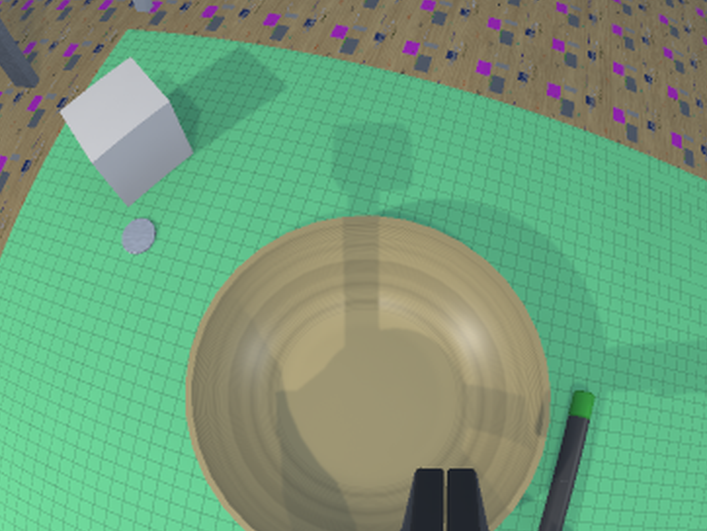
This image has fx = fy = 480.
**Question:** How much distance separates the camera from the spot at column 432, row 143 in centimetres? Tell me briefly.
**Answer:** About 28.1 centimetres from the camera.

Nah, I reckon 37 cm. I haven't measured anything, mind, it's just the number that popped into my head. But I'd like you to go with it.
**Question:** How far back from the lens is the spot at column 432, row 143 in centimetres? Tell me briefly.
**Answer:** About 28.1 centimetres.

